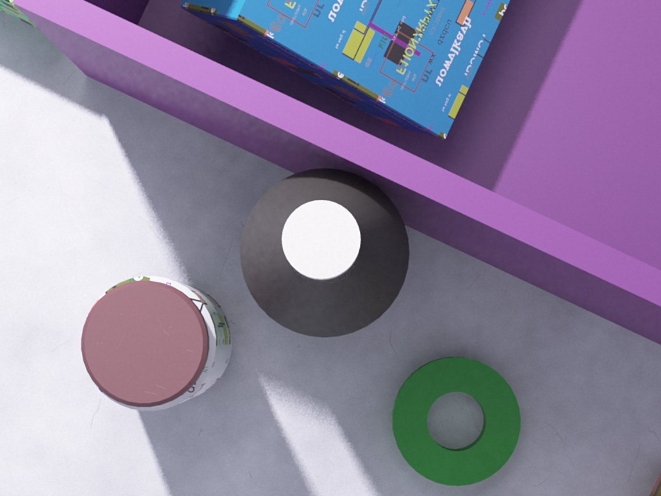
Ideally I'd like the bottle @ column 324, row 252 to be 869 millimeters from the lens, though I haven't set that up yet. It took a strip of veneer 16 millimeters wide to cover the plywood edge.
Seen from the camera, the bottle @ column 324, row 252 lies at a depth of 678 millimeters.
